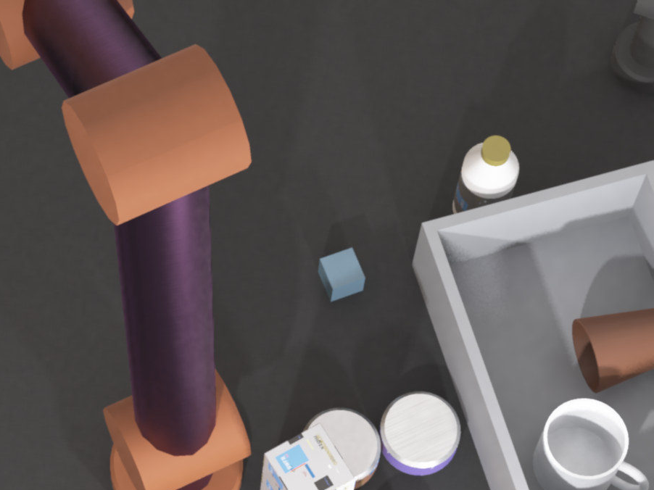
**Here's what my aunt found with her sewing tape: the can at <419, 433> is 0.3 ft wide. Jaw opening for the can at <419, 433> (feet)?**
0.3 ft.

